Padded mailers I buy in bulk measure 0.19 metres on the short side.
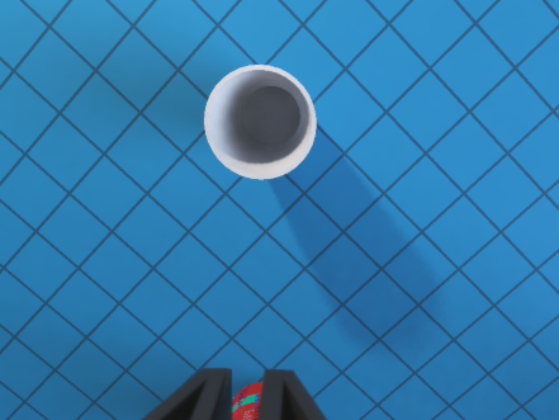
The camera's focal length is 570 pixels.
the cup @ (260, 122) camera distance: 0.469 metres
